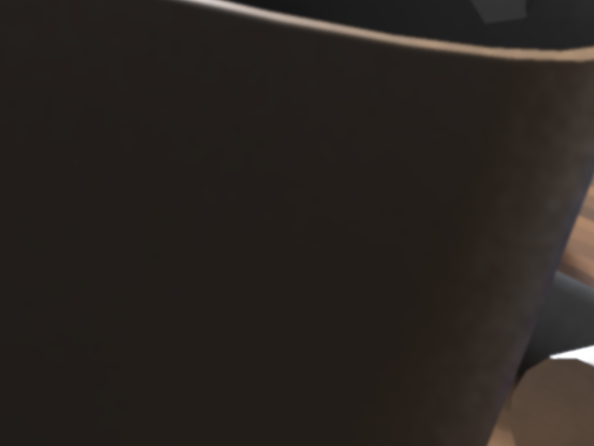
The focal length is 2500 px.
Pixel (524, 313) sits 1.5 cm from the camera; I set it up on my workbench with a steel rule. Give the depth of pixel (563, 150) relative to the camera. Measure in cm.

30.9 cm

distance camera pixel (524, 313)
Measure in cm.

Roughly 32.5 cm. The 1.5 cm figure must have the wrong number or unit.

